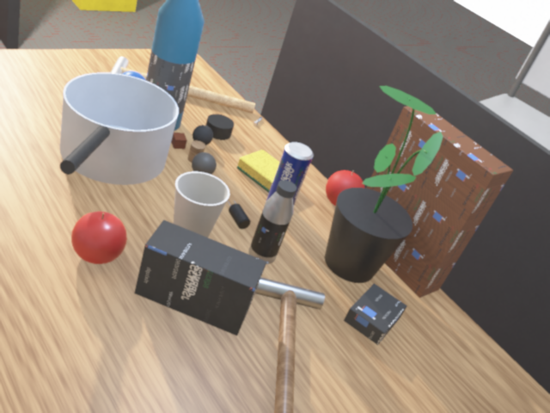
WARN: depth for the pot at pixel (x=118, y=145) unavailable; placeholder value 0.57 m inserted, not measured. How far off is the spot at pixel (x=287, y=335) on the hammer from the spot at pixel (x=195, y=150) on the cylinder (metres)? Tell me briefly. About 0.458 m apart.
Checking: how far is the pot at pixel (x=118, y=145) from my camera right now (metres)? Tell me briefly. Depth: 1.028 m.
